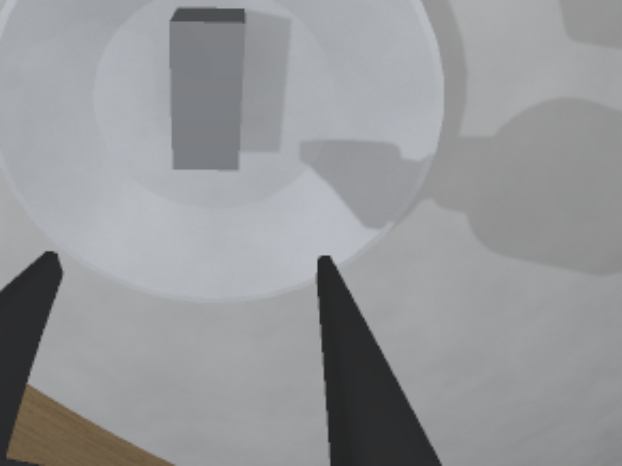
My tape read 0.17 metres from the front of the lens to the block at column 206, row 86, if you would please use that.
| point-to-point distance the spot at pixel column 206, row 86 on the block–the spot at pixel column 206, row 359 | 0.201 metres |
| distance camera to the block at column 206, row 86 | 0.17 metres |
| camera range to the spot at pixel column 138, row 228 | 0.224 metres |
